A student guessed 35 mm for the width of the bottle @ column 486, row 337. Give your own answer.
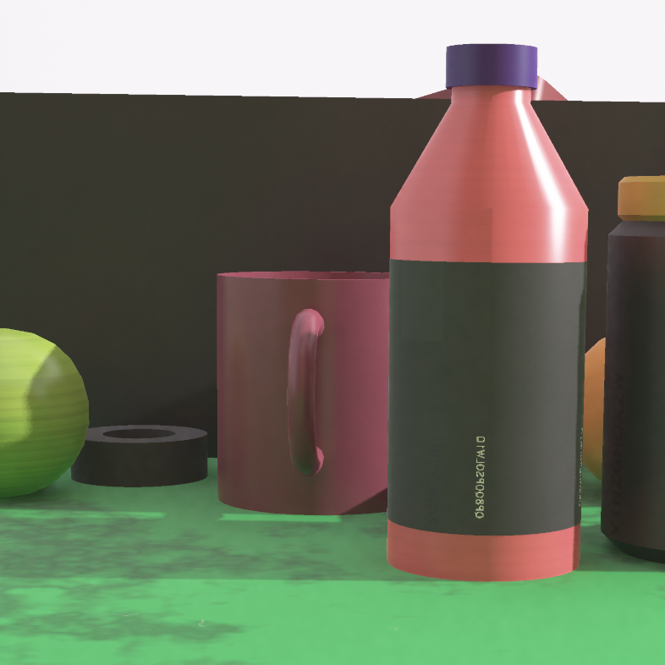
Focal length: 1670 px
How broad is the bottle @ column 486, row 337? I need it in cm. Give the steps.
Distance from the camera ≈ 54.5 cm
Opposite edges: (389, 311), (586, 314)
Size in the image = √((586 − 389)² + (314 − 311)²) = 197 px
Real size = distance from the camera × size in the image / focal length = 54.5 × 197 / 1670 = 6.4 cm
